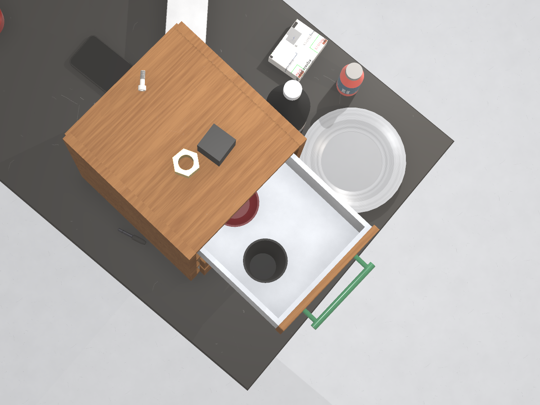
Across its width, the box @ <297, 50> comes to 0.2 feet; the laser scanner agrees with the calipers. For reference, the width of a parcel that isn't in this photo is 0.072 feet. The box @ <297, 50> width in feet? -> 0.2 feet
